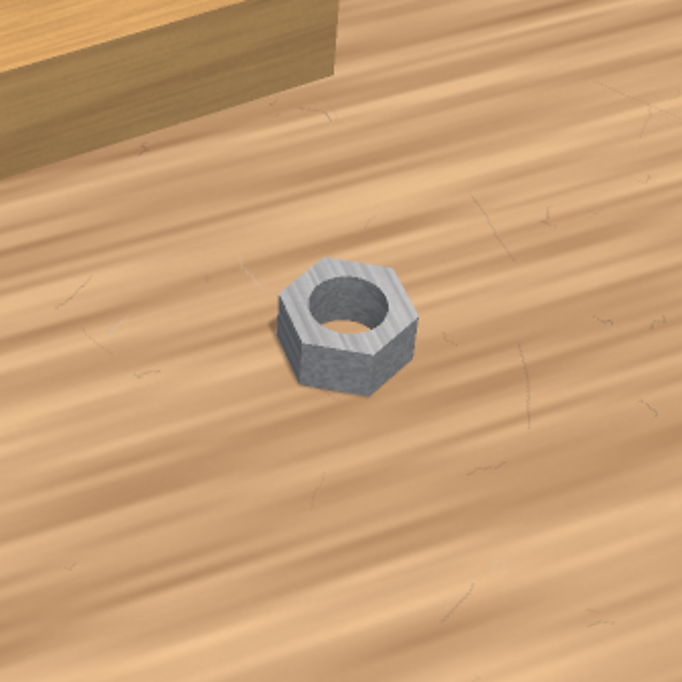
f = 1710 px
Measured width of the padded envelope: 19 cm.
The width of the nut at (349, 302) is 1.8 cm.
